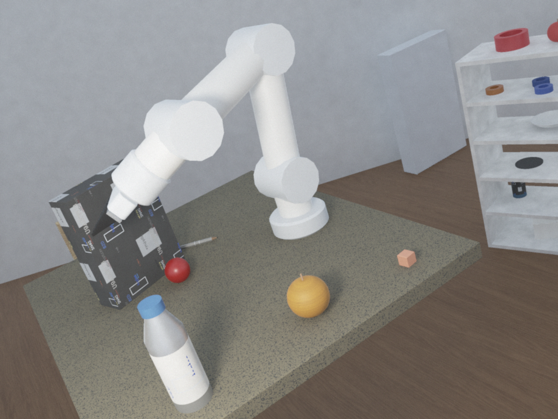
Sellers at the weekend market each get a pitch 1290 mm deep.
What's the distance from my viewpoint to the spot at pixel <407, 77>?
3036 mm.
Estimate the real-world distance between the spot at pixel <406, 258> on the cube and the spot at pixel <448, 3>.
2691 mm.
